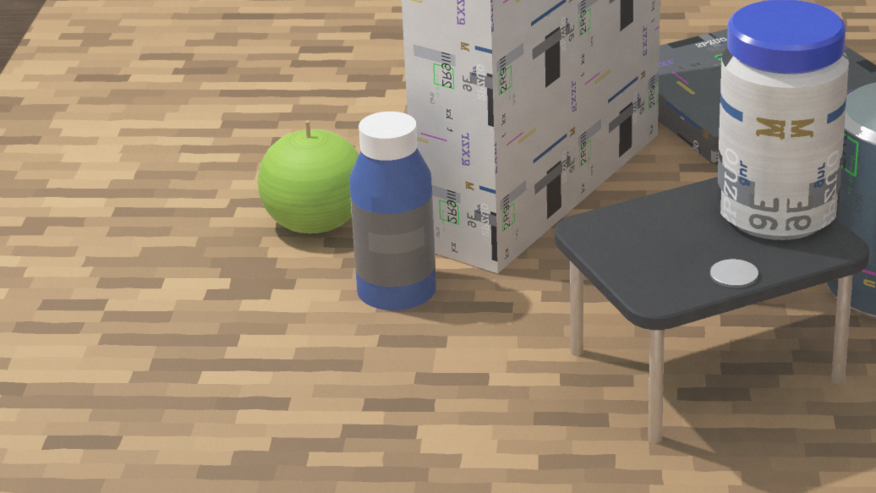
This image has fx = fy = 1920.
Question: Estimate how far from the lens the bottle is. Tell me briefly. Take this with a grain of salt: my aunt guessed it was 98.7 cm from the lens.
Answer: About 100.6 cm.

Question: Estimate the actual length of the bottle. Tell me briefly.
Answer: Somewhere around 10.8 cm.

